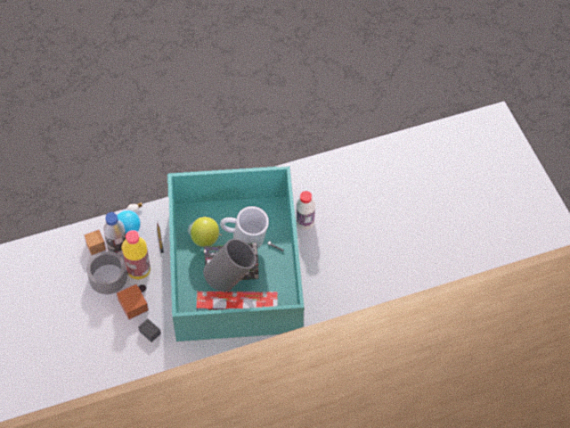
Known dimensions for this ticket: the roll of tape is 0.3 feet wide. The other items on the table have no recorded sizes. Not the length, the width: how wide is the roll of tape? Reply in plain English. 0.3 feet wide.
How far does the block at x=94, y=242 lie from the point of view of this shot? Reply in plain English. The depth is 10.1 feet.
